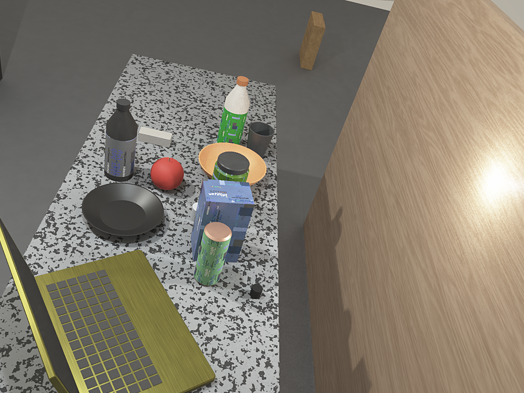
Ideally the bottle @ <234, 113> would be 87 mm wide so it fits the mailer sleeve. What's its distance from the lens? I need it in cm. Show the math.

Physical span ≈ 6.3 cm
Edge pixels: (224, 108), (247, 113)
Apparent span = √((247 - 224)² + (113 - 108)²) = 24 px
Focal length ≈ 490 px
Distance = focal length × physical span / apparent span = 490 × 6.3 / 24 = 128.6 cm
